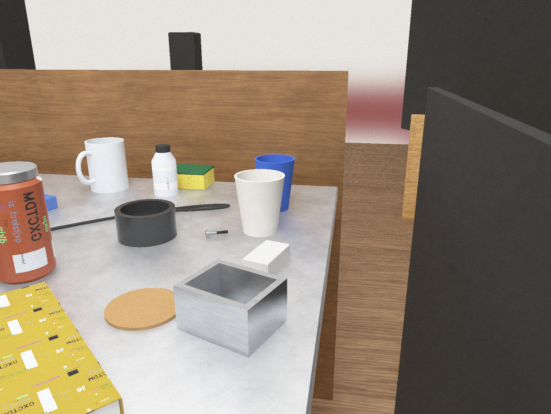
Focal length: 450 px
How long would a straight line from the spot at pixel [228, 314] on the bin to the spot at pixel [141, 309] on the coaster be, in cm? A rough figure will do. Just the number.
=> 13
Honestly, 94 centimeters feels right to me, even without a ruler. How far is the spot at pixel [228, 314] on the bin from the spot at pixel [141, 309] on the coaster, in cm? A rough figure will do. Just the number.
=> 13
